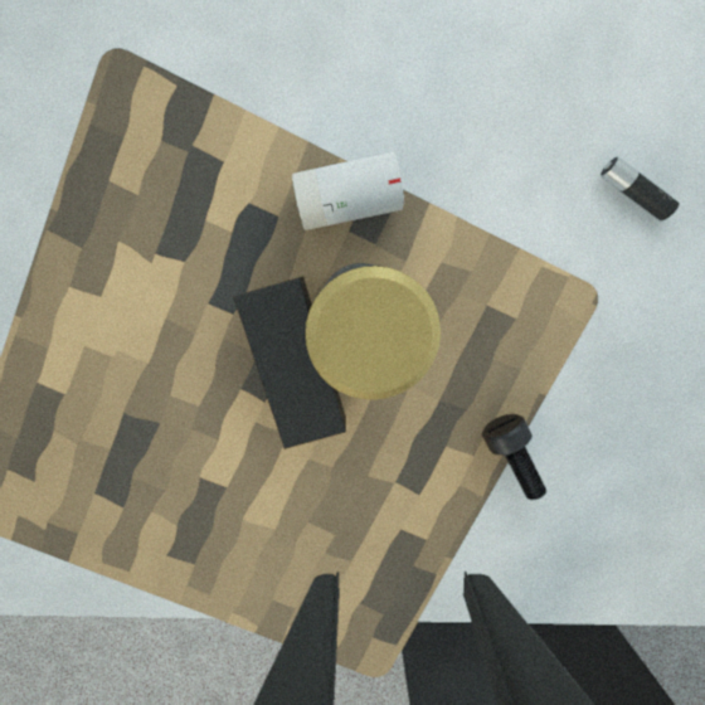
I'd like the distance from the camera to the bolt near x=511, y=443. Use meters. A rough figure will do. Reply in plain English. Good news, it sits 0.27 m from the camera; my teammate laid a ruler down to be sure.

The camera is separated from the bolt near x=511, y=443 by 0.27 m.

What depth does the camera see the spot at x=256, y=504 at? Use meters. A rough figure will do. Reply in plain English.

The range from the camera to the spot at x=256, y=504 is 0.3 m.

